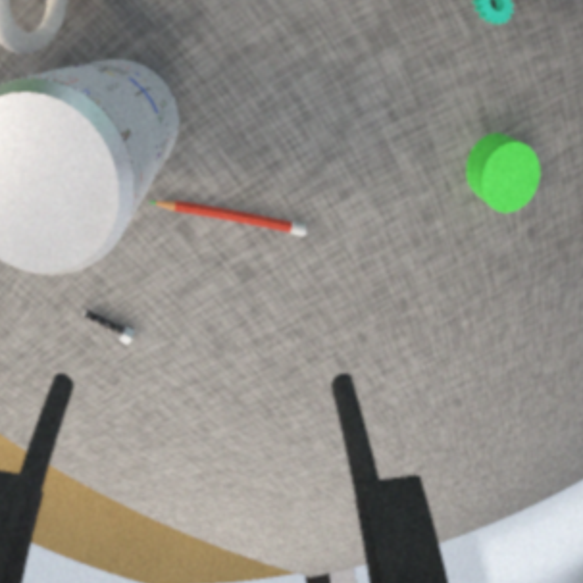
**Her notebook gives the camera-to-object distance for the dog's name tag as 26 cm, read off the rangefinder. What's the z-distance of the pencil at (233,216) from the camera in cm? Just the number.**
22.8

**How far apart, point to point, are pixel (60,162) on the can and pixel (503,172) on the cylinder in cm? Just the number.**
23.5

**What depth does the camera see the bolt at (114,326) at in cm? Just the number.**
26.7

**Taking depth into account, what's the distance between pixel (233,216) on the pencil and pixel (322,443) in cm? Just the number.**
28.2

